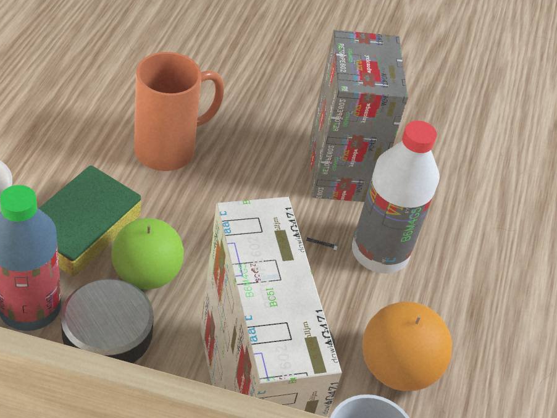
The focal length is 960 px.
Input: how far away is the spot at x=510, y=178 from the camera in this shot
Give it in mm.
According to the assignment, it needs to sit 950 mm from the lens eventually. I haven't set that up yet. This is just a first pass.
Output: About 1125 mm.
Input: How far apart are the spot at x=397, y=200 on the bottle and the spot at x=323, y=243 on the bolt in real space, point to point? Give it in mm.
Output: About 122 mm.
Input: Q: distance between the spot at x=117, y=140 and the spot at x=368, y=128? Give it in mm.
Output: About 291 mm.
